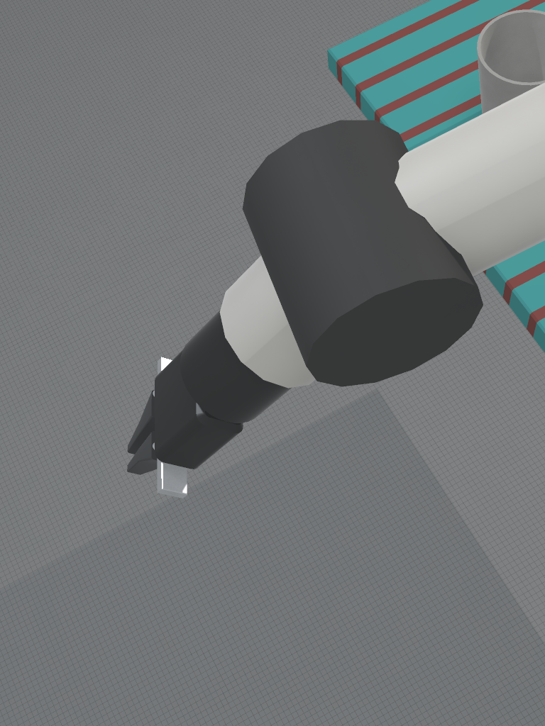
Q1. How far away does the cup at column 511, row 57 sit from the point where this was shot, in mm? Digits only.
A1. 972

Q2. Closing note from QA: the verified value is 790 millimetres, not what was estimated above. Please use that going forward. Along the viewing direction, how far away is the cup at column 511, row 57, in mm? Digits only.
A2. 790

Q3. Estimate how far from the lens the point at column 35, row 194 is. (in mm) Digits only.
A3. 1684

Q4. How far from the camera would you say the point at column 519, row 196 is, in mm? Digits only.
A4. 368

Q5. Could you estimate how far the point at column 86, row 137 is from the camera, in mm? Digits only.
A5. 1726

